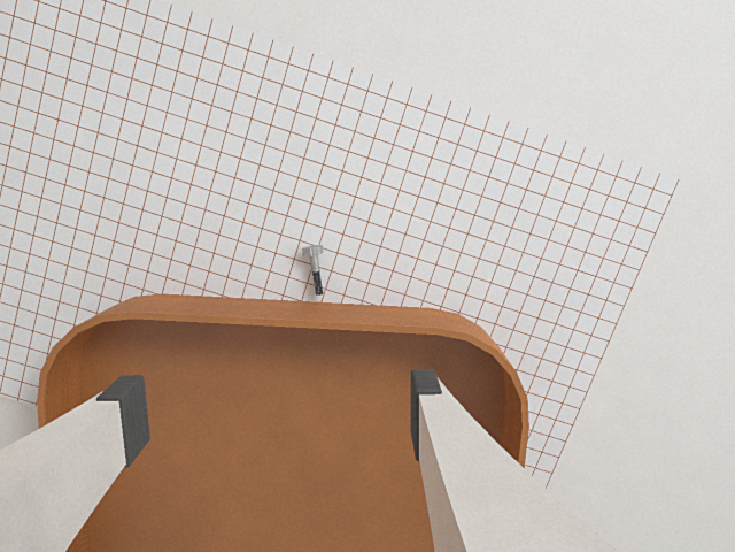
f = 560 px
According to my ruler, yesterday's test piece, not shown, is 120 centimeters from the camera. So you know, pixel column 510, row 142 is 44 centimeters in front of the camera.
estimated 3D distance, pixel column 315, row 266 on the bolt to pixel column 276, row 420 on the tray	14 centimeters.
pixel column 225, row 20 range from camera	43 centimeters.
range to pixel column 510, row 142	44 centimeters.
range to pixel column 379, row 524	50 centimeters.
